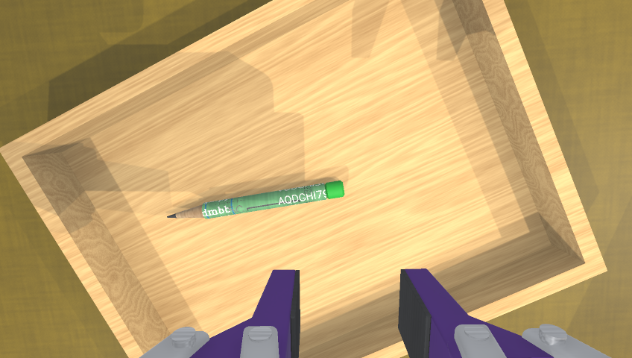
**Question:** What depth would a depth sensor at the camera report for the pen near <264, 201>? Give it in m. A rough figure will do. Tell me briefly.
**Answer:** Roughly 0.17 metres from the viewpoint.

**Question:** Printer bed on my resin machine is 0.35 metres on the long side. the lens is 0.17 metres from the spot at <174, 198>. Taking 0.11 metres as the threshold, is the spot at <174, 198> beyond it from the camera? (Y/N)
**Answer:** Y

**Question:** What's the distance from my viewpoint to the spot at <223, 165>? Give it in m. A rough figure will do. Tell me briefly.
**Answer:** Depth: 0.17 metres.

